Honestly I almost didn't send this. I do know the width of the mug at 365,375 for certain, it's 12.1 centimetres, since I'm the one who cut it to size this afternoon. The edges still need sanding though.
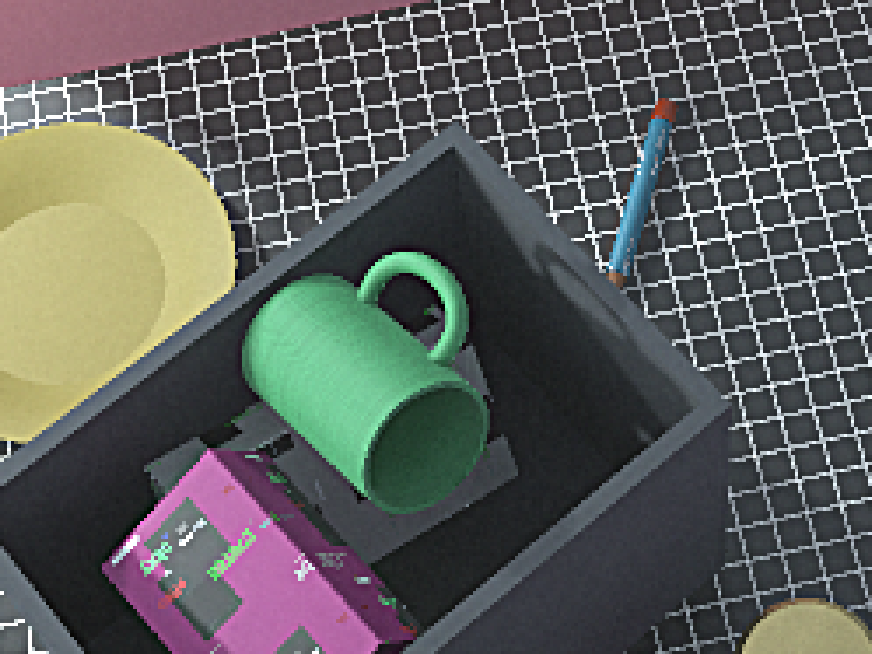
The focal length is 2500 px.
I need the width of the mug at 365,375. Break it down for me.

Physical size ≈ 12.1 cm (as stated)
No estimate is needed, so the answer is 12.1 cm.
